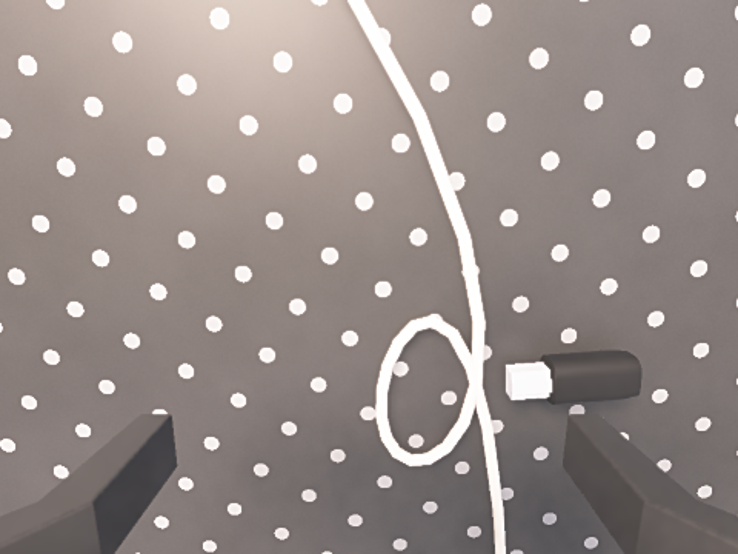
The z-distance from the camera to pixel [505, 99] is 13.8 cm.
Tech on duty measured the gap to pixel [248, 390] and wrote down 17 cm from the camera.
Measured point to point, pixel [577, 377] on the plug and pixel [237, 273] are 13.8 cm apart.
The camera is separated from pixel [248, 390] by 17 cm.
